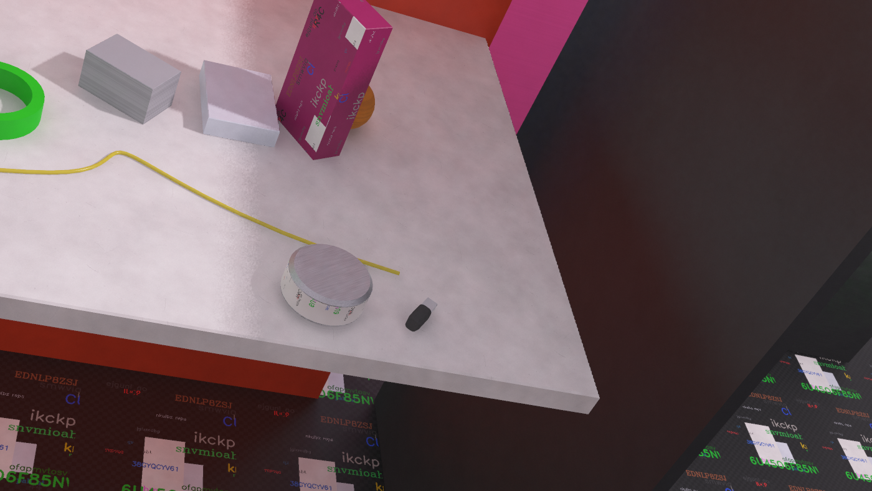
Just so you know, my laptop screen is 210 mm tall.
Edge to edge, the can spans 82 mm.
